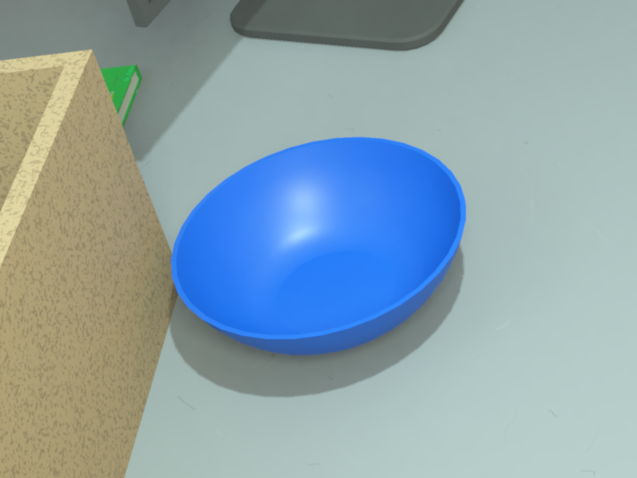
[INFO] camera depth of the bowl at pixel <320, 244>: 0.927 m.
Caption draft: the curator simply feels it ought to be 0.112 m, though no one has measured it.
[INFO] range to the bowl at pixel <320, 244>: 0.927 m.
